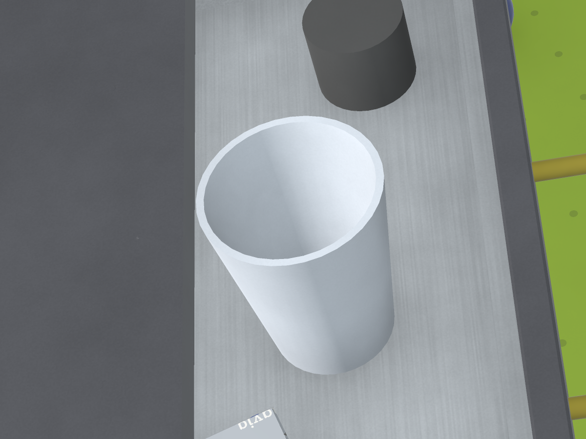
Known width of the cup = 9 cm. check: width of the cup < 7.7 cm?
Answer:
no
